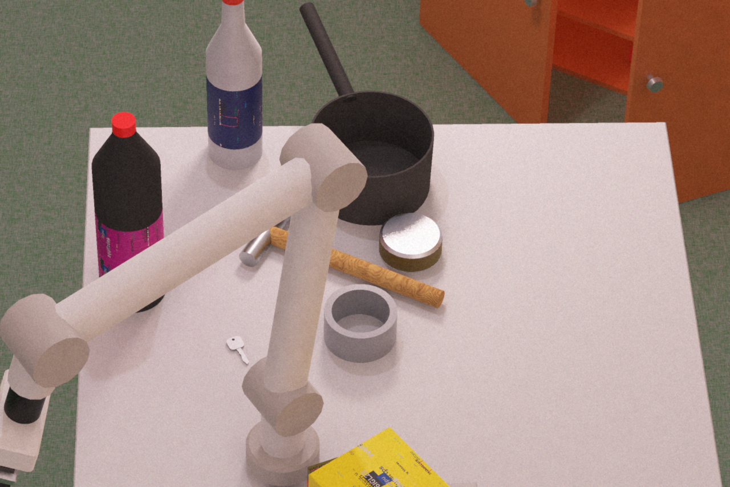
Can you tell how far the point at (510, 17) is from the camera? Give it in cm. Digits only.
496

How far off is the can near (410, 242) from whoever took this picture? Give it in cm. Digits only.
382

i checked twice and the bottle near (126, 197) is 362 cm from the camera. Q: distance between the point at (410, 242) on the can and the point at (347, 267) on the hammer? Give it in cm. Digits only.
9

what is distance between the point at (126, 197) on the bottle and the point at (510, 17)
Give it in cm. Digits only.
149

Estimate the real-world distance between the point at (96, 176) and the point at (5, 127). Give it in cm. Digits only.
148

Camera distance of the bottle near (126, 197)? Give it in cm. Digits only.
362

